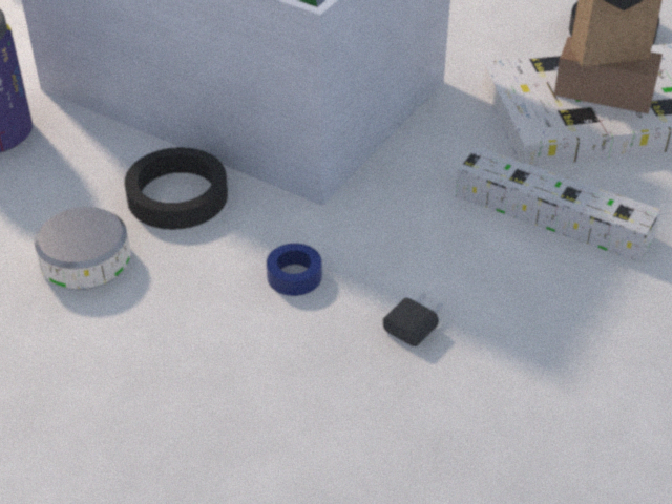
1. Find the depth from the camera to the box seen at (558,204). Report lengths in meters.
approximately 1.076m
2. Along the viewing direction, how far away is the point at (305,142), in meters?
approximately 1.088m
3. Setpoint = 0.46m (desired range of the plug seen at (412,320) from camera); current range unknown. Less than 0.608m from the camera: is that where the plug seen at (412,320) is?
no
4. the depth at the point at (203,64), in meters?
approximately 1.103m
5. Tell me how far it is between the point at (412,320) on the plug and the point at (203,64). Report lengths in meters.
approximately 0.336m
